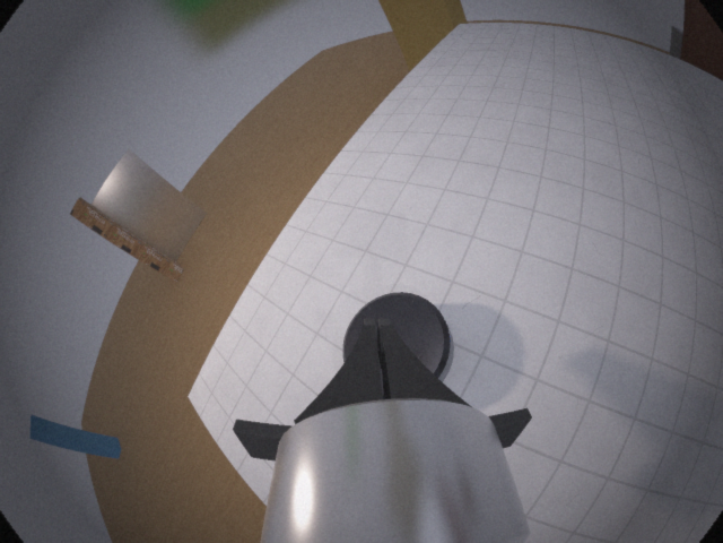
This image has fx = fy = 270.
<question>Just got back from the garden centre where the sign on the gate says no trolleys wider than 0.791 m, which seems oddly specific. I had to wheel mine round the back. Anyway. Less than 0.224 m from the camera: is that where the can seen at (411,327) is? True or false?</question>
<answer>true</answer>
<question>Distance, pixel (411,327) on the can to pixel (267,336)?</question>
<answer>around 0.179 m</answer>
